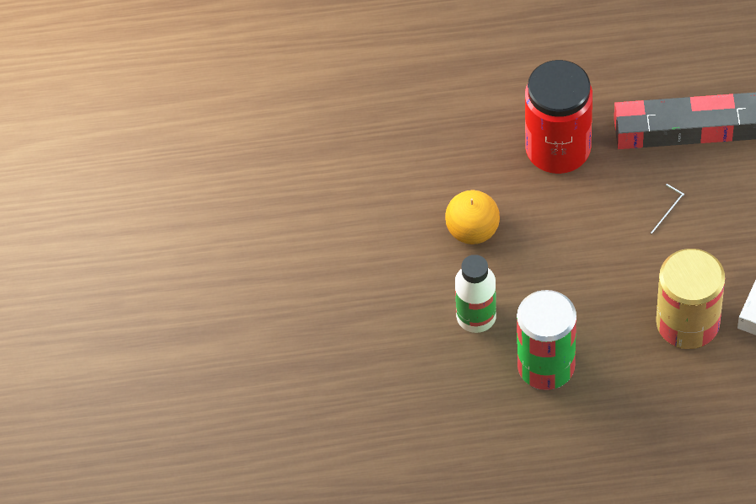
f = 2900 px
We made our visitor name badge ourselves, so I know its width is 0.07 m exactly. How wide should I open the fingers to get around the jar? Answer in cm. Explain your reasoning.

Distance from the camera ≈ 338.1 cm
Edges: (525, 116), (591, 116)
Size in the image = 591 − 525 = 66 px
Actual size = distance from the camera × size in the image ÷ focal length = 338.1 × 66 ÷ 2900 = 7.7 cm
